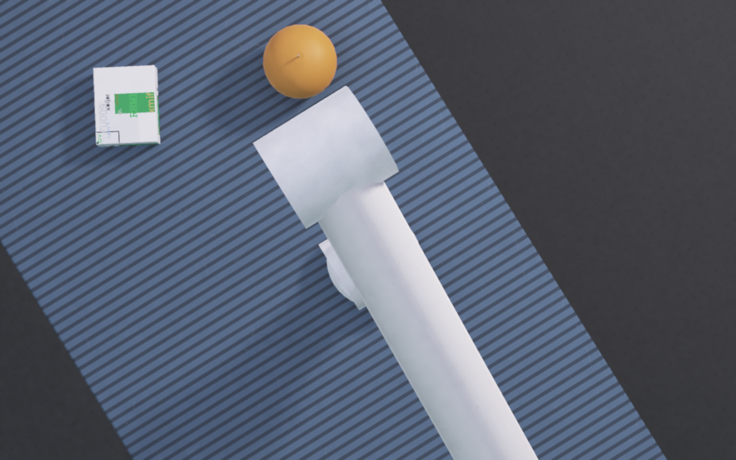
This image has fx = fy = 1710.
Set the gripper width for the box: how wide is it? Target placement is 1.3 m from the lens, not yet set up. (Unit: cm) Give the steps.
Depth ≈ 192.6 cm
Endpoints: (95, 107), (158, 104)
Apparent span = sqrt((158 - 95)^2 + (107 - 104)^2) = 63 px
Physical span = depth * apparent span / focal length = 192.6 * 63 / 1710 = 7.1 cm
